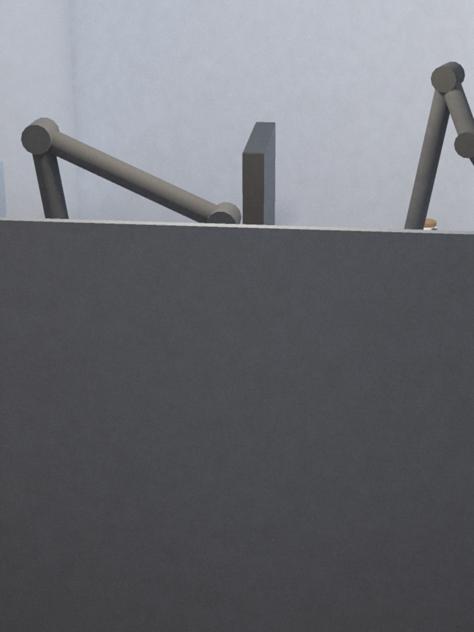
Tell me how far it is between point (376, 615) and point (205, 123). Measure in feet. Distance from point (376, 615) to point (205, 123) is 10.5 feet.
10.5 feet
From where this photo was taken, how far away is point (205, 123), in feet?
Approximately 17.5 feet
